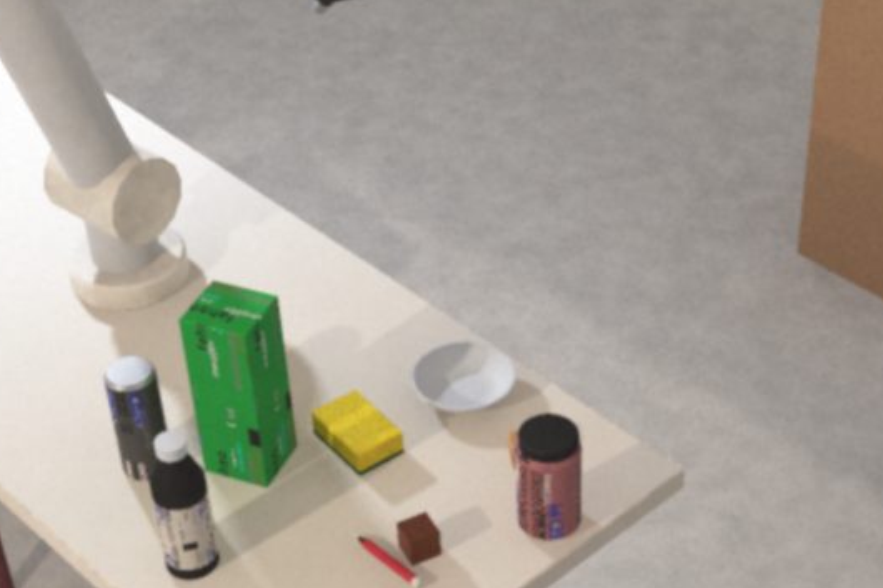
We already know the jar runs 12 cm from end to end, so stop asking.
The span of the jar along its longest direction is 12 cm.
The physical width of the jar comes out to 6 cm.
